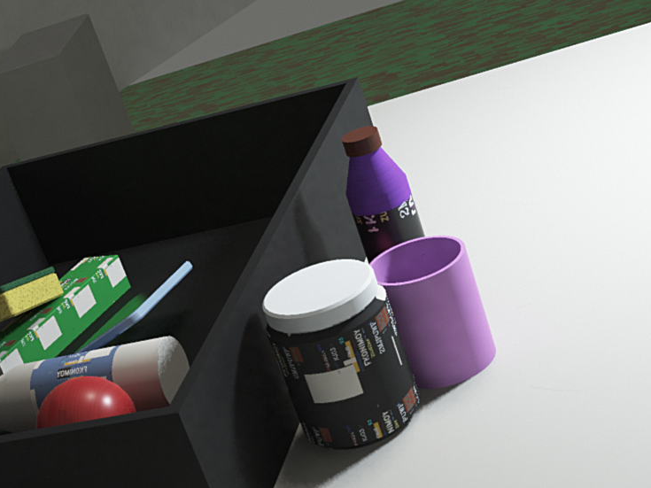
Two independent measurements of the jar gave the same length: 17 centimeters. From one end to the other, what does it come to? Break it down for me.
Real size ≈ 17.0 cm (given)
Answer: 17.0 cm
